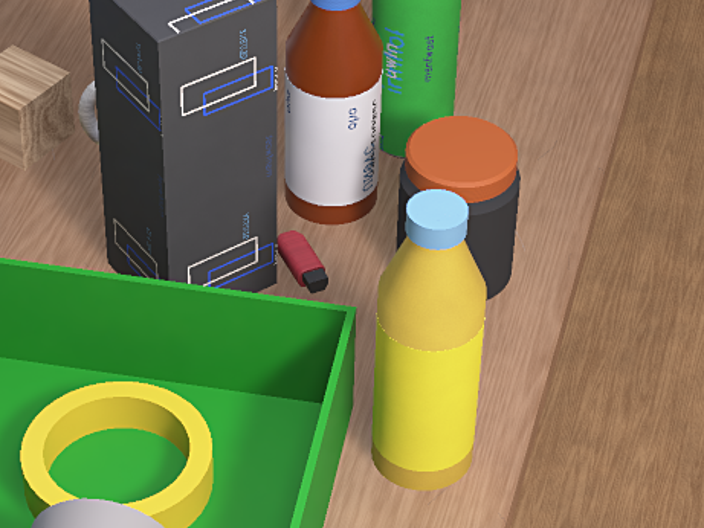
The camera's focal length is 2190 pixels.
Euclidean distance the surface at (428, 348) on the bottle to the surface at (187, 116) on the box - 18.2 centimetres
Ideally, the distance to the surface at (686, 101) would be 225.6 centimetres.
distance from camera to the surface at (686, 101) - 241.1 centimetres
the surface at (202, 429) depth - 114.8 centimetres
